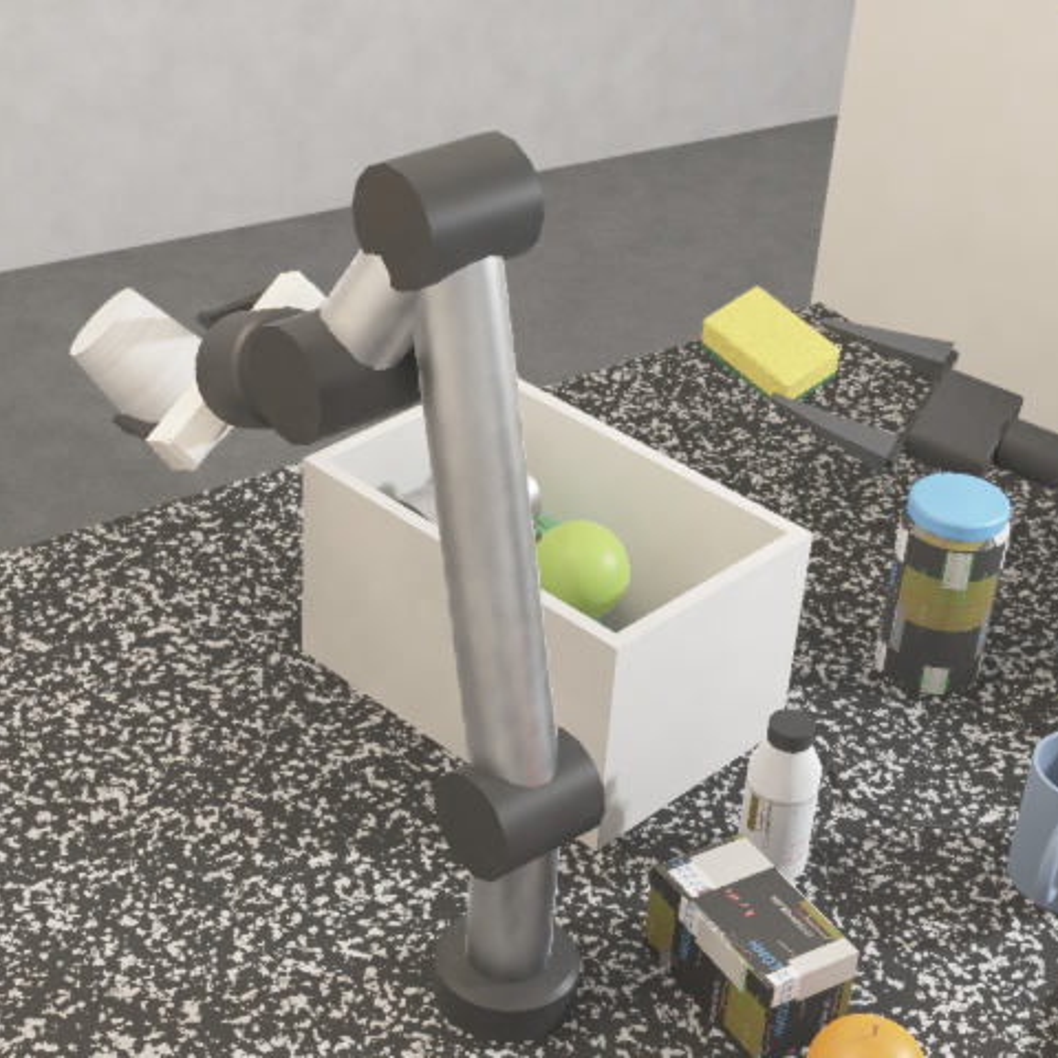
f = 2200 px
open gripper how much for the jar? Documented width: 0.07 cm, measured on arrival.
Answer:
I think there's been a mix-up: it looks like 0.07 meters, not 0.07 cm.
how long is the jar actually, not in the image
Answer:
roughly 0.17 meters
